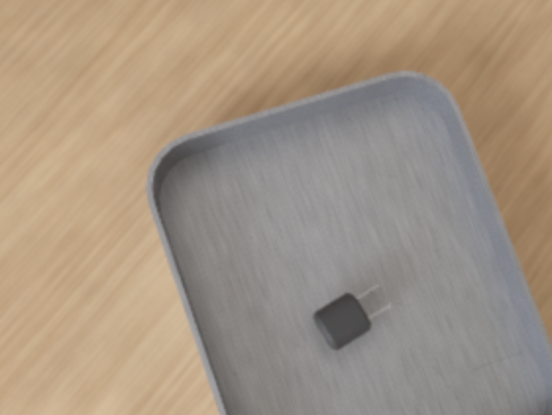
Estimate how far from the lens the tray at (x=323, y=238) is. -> Approximately 0.443 metres
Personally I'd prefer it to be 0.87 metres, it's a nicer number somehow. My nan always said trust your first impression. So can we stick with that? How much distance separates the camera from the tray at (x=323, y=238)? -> Approximately 0.443 metres
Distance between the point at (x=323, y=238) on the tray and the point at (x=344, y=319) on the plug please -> Approximately 0.054 metres
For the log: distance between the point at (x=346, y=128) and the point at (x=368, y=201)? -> Approximately 0.045 metres
